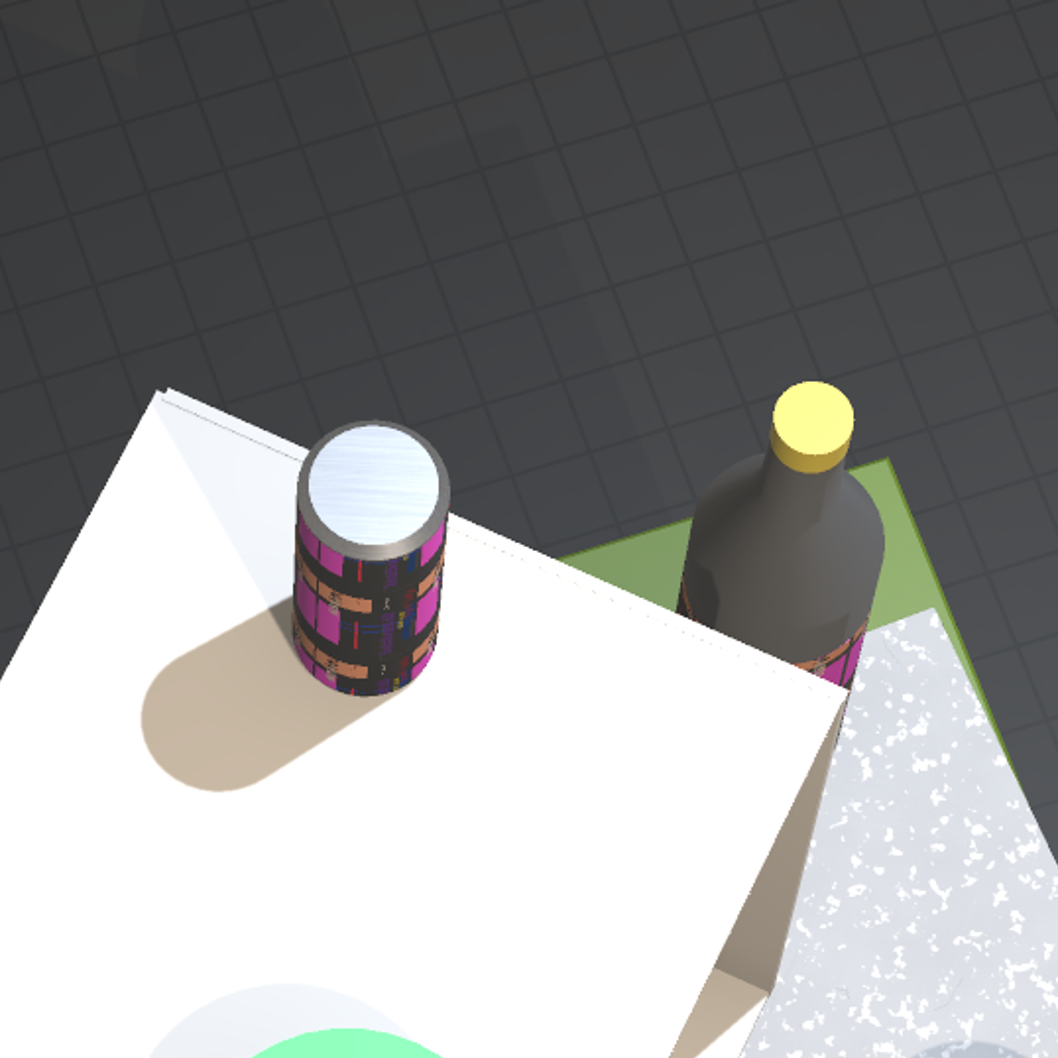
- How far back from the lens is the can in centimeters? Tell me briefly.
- Maybe 222 cm.
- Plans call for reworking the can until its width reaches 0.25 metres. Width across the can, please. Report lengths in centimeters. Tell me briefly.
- About 5 cm.
